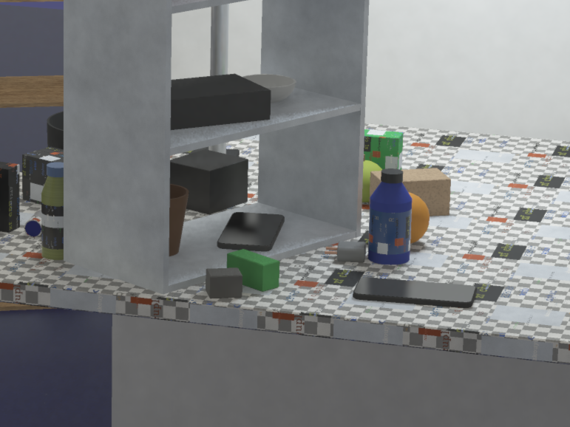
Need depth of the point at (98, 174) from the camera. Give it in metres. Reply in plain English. Close to 3.12 m.
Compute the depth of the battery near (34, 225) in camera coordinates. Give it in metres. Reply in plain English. 3.3 m from the camera.
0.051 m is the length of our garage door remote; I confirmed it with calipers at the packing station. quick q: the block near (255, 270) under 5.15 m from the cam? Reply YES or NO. YES
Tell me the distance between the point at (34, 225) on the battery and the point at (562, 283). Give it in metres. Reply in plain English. Straight line: 0.74 m.
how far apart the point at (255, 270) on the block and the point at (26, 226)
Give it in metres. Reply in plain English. About 0.38 m apart.
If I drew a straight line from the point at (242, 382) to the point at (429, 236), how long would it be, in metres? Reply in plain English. Looks like 0.89 m.
